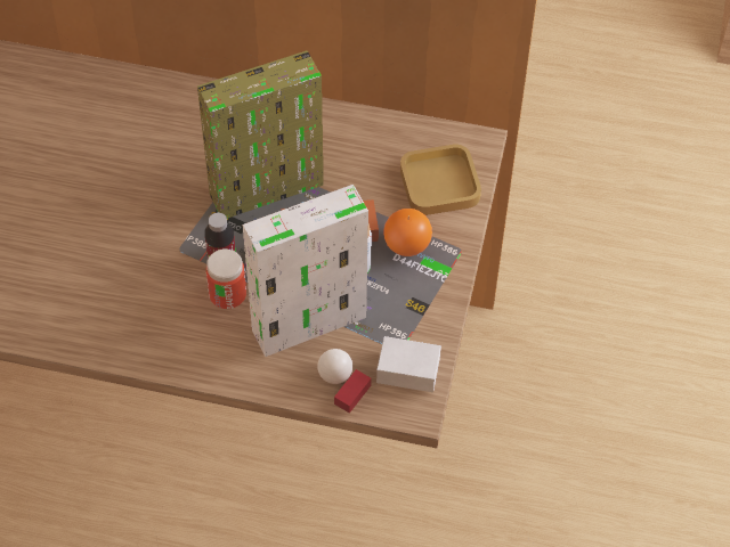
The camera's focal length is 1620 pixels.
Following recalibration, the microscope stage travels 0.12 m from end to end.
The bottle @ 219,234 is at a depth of 2.68 m.
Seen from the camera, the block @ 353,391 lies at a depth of 2.59 m.
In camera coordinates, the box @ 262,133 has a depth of 2.67 m.
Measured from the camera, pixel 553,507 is 3.42 m away.
